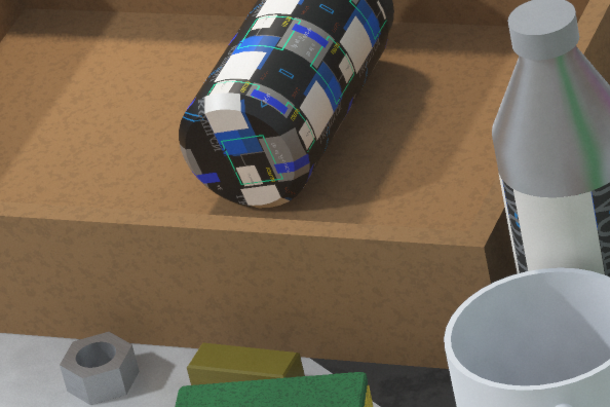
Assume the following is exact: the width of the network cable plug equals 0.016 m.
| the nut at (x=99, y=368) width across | 0.04 m |
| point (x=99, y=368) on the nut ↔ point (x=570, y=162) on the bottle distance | 0.27 m |
